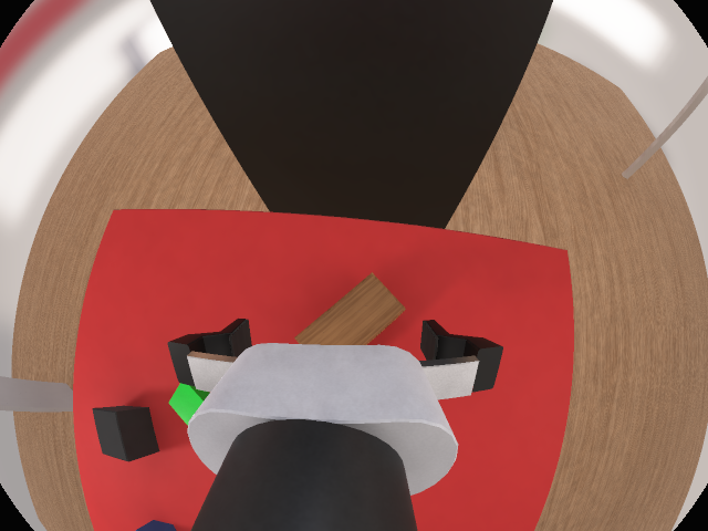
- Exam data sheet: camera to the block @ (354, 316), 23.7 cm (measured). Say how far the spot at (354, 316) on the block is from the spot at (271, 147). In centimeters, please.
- 78 cm
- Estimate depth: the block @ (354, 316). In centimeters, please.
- 23.7 cm
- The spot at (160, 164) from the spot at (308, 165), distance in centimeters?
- 242.1 cm
